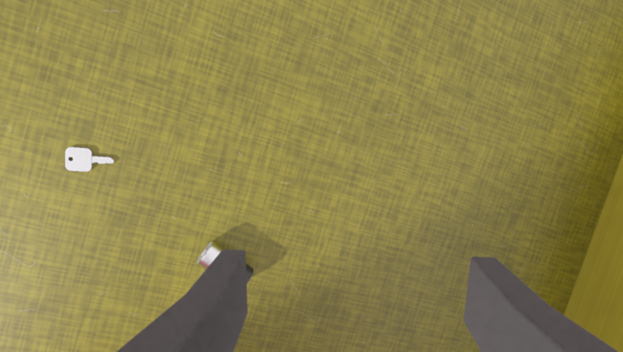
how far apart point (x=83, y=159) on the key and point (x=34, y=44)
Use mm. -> roughly 104 mm
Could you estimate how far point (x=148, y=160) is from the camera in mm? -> roughly 351 mm
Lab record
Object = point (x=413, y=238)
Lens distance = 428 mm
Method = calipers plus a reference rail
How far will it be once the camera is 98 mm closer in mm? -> 330 mm
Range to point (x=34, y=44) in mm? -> roughly 319 mm
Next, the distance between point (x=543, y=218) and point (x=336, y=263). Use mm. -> roughly 272 mm
